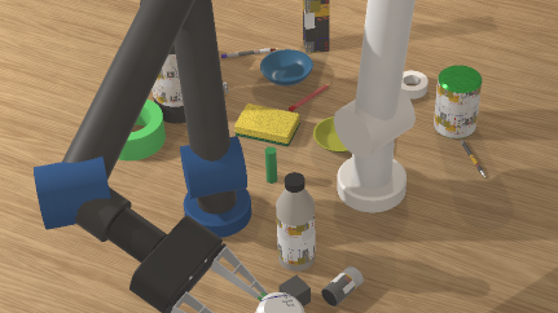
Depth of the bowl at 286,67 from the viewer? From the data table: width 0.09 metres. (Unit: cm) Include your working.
True size = 9.0 cm (given)
Edges: (260, 67), (311, 67)
Size in pixels = 311 − 260 = 51 px
Focal length ≈ 1080 px
Distance = focal length × true size ÷ size in pixels = 1080 × 9.0 ÷ 51 = 190.6 cm
